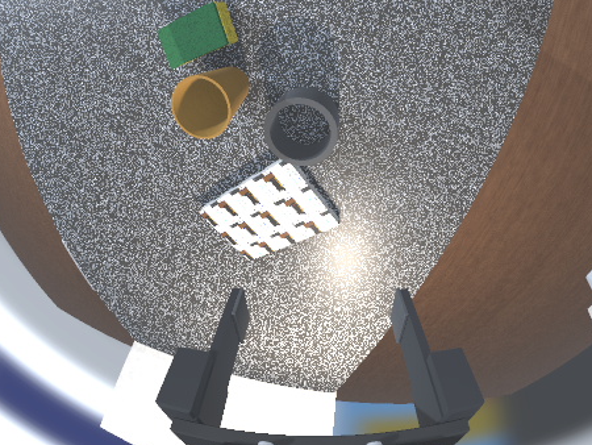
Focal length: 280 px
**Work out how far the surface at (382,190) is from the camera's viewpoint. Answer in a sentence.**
The surface at (382,190) has a depth from the camera of 0.421 m.

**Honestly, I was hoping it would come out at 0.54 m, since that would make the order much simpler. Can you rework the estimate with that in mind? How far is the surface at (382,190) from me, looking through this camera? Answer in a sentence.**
Relative to the camera, the surface at (382,190) sits at a depth of 0.421 m.

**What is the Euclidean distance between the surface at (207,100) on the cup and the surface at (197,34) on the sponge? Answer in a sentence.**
A straight line from the surface at (207,100) on the cup to the surface at (197,34) on the sponge would be 0.09 m long.

